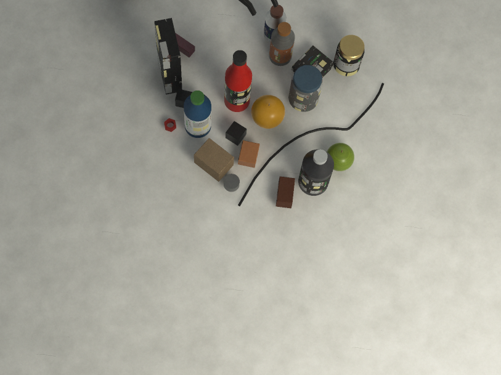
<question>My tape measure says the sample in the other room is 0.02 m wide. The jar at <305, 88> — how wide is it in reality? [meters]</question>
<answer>0.07 m.</answer>
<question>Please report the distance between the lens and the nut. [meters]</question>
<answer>2.46 m.</answer>
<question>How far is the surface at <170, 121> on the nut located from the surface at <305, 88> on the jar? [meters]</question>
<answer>0.32 m.</answer>
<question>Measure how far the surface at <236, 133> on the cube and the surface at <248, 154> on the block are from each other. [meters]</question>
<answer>0.06 m.</answer>
